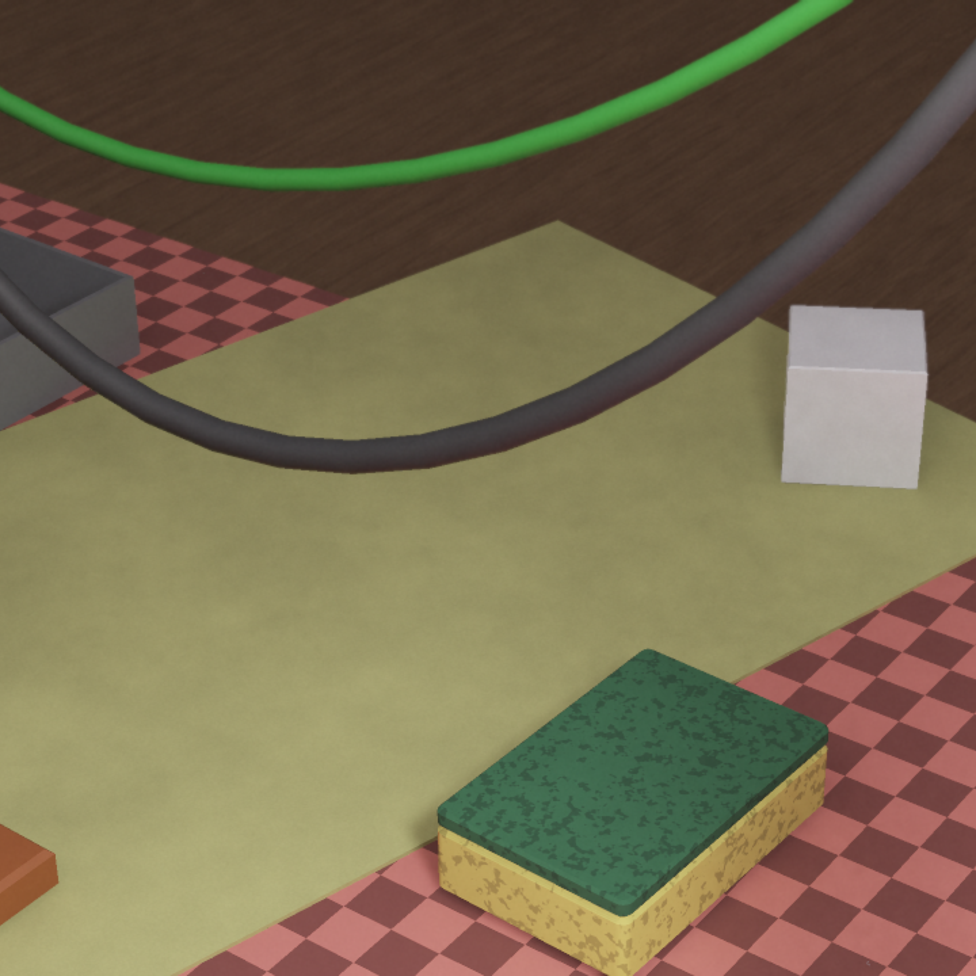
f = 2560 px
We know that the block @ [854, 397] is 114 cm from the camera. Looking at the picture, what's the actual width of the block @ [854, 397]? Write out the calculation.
Distance from the camera ≈ 114.0 cm (from the question)
Edges: (784, 393), (925, 400)
Apparent size = √((925 − 784)² + (400 − 393)²) = 141 px
True size = distance from the camera × apparent size / focal length = 114.0 × 141 / 2560 = 6.3 cm
